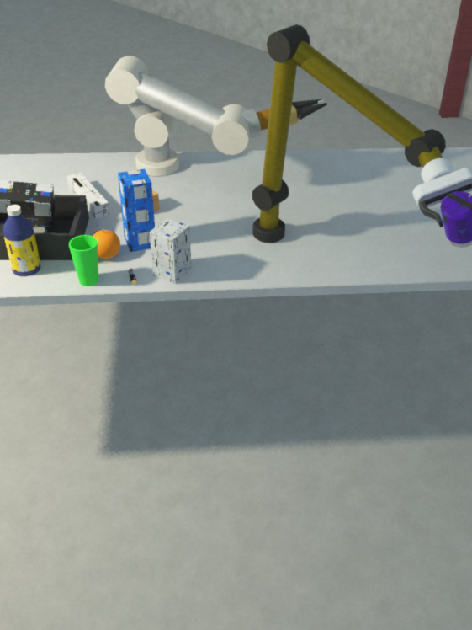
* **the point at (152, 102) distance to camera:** 200 cm.
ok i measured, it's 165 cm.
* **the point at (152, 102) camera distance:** 165 cm.
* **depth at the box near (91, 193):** 165 cm.
